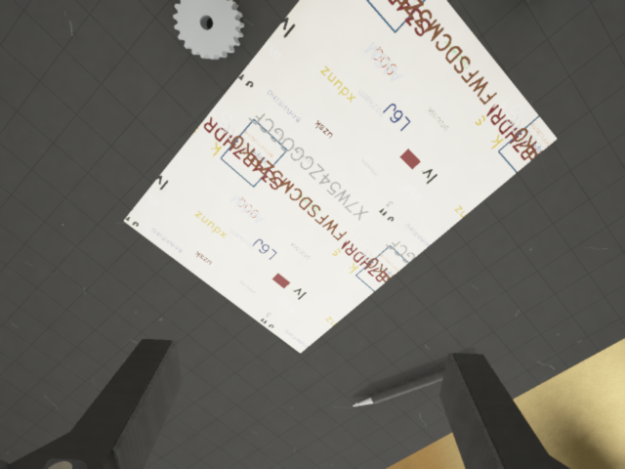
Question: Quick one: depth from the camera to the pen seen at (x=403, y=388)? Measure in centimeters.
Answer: 39.9

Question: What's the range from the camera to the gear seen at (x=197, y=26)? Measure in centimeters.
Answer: 26.1

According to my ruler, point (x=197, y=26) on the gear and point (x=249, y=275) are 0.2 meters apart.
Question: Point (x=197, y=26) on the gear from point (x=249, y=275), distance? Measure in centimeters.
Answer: 20

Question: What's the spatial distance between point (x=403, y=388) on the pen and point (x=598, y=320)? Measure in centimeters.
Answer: 19.4

